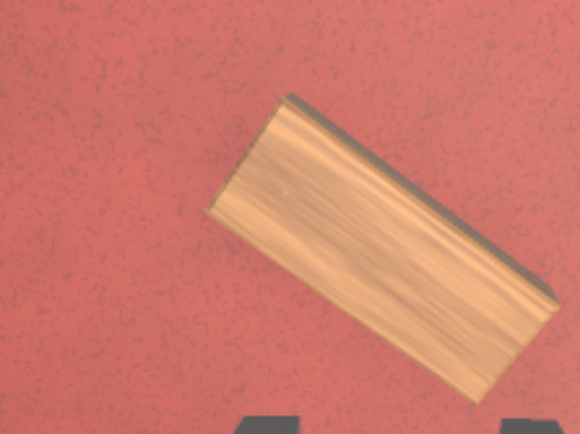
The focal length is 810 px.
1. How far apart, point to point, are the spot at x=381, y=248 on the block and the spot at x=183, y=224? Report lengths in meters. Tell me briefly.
0.065 metres
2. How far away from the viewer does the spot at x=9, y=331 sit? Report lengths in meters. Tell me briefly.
Roughly 0.271 metres.
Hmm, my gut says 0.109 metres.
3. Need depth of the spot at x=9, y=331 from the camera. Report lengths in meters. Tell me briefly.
Roughly 0.271 metres from the viewpoint.
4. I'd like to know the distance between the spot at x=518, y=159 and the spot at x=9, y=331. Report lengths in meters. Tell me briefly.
Close to 0.168 metres.
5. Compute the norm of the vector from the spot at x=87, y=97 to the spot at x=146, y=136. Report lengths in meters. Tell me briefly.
~0.02 metres
